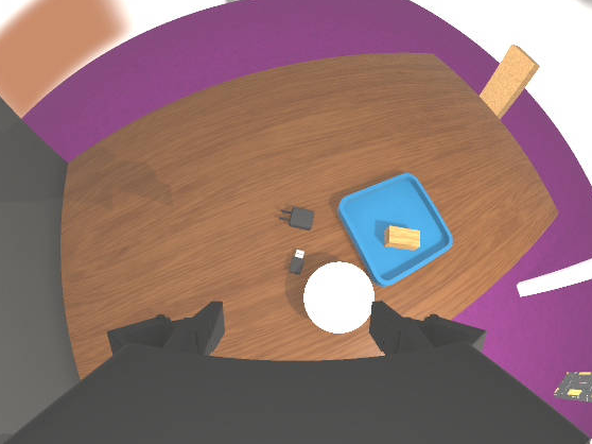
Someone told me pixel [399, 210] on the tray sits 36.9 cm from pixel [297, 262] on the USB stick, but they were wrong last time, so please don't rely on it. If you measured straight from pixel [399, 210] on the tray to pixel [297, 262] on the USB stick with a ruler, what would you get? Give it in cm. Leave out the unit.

20.1

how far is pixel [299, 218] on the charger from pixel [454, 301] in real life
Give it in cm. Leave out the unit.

30.5

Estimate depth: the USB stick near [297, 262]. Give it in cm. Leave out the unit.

35.8

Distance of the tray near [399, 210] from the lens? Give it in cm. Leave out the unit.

39.9

